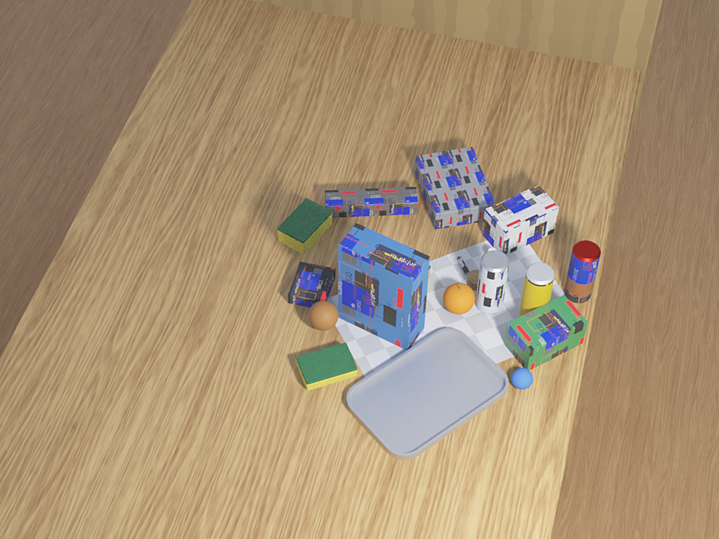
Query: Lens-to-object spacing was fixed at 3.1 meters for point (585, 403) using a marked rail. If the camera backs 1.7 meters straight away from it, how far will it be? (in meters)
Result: 4.8
